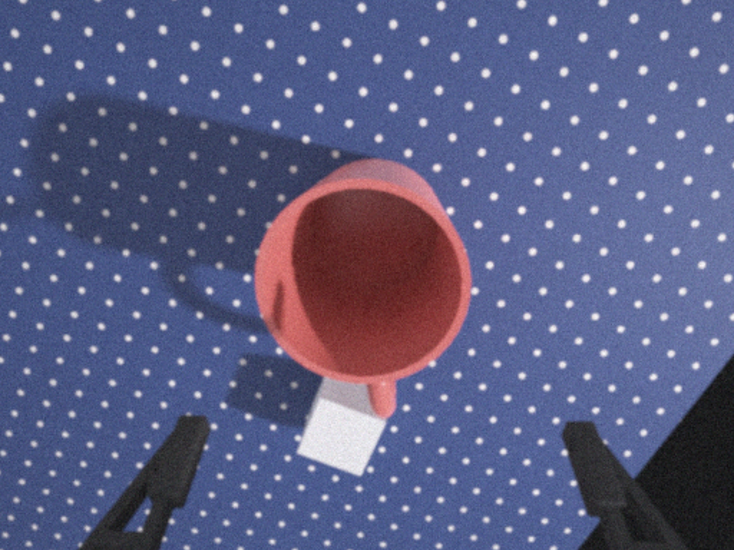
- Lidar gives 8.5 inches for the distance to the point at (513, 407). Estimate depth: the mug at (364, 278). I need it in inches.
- The camera depth at the mug at (364, 278) is 7.8 inches.
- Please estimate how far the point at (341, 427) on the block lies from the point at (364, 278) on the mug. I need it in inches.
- The 3D distance between the point at (341, 427) on the block and the point at (364, 278) on the mug comes to 2.4 inches.
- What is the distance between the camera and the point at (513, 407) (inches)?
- The depth of the point at (513, 407) is 8.5 inches.
